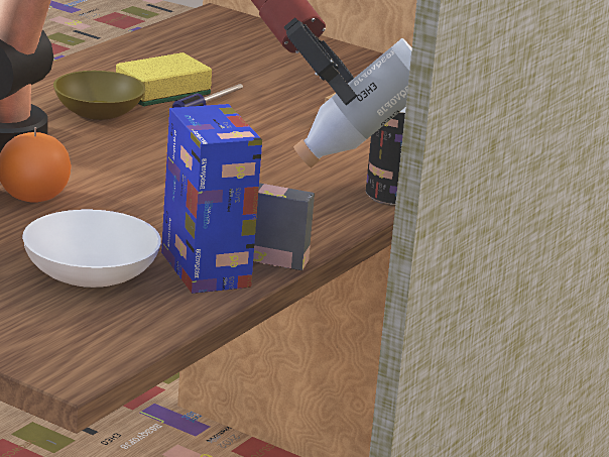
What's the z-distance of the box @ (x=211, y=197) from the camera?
2.1 m
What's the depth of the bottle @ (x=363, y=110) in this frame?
2.2 m
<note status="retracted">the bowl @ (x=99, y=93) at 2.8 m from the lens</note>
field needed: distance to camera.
2.6 m
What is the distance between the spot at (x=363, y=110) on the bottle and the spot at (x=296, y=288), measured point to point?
0.2 m
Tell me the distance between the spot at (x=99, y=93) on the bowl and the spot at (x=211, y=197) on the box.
0.6 m
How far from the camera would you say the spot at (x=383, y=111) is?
2.2 m
